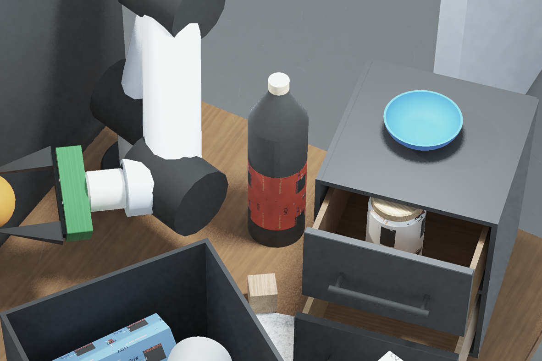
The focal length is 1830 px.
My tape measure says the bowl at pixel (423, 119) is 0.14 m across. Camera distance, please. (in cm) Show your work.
True span = 14.0 cm, as given
Opposite edges: (384, 120), (462, 120)
Span in the image = 462 - 384 = 78 px
Distance = focal length * true span / span in the image = 1830 * 14.0 / 78 = 328.5 cm
